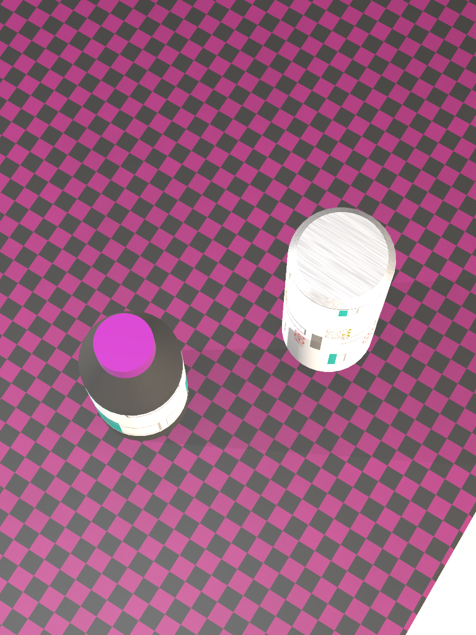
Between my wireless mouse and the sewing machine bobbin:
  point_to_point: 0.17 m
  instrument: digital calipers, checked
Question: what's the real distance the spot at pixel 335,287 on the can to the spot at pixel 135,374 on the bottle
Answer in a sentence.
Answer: I'd say 0.109 m.

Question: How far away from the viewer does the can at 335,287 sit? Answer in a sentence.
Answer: The depth is 0.625 m.

